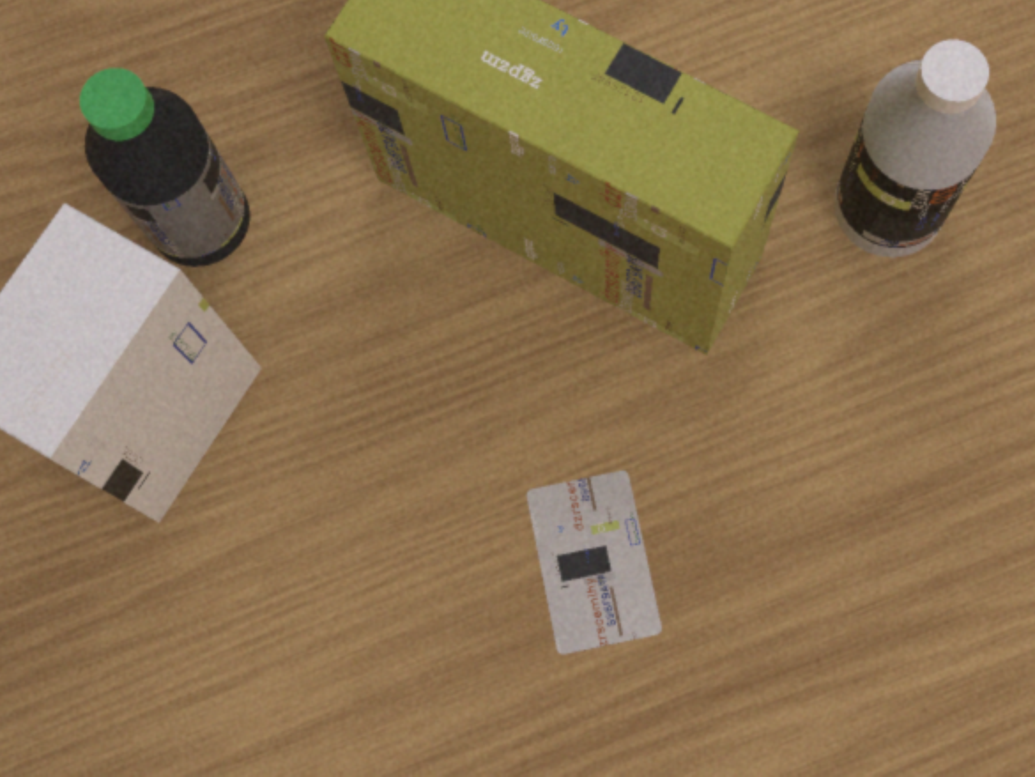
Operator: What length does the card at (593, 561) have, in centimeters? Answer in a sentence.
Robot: It comes to about 8.5 cm.
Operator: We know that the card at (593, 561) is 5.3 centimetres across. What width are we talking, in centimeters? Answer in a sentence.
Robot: No need to estimate: it's 5.3 cm.
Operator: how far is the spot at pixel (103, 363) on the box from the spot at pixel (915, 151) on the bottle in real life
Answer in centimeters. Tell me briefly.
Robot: Straight line: 37.2 cm.
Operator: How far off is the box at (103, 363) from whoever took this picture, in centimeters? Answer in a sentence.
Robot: The depth is 64.1 cm.
